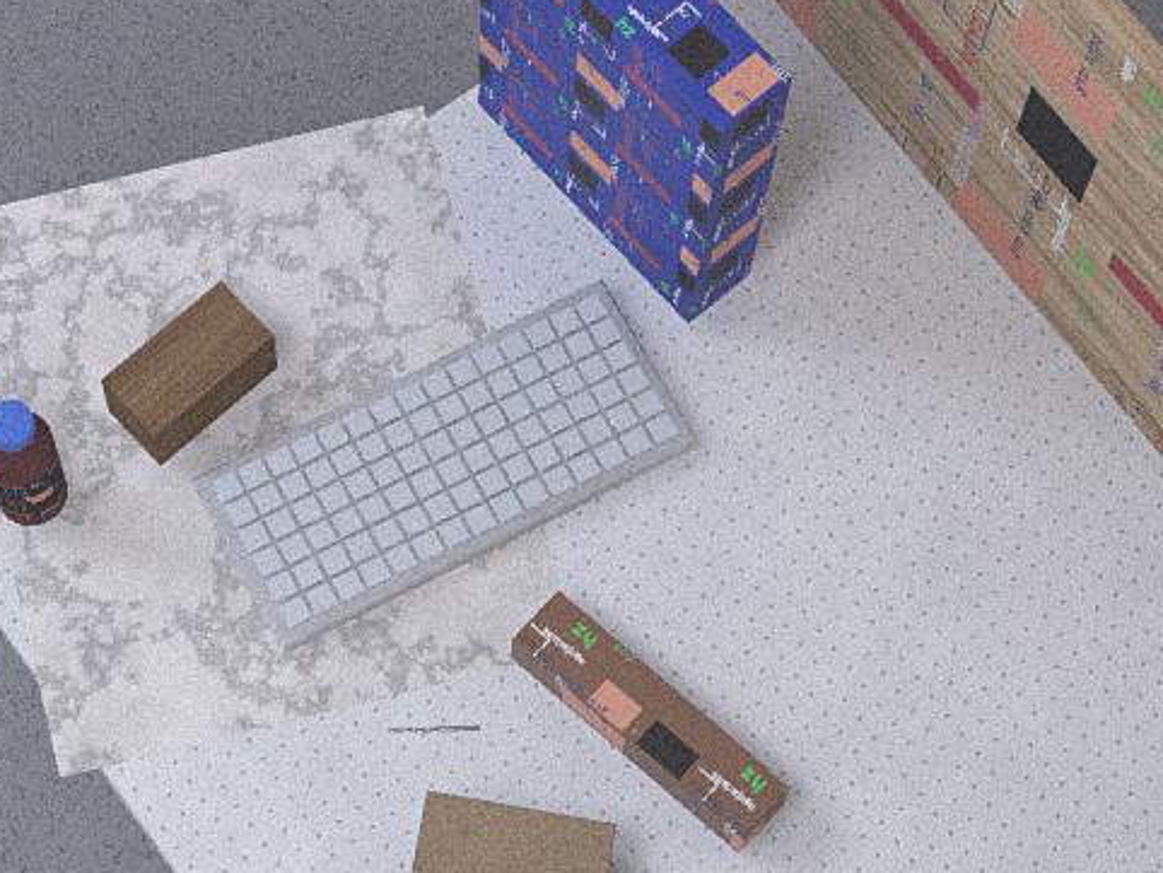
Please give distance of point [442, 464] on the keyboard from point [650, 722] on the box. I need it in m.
0.22 metres.
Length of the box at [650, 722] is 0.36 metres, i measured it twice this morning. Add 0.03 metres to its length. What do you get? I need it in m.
0.39 metres.
